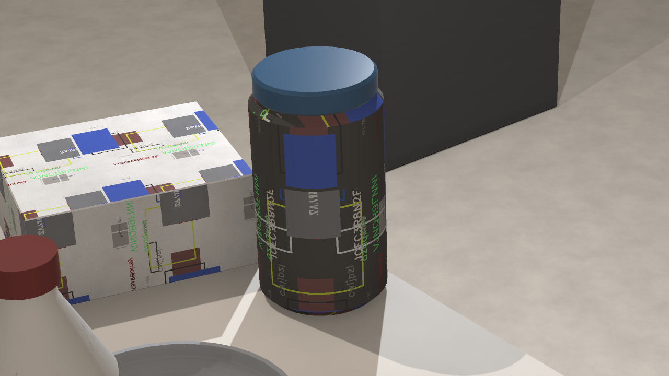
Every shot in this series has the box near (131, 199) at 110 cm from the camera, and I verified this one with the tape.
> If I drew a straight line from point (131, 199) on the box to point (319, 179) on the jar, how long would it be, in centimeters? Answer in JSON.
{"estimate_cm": 15.3}
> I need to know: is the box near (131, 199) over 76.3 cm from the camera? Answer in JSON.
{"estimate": true}
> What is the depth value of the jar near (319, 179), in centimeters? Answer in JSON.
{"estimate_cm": 103.5}
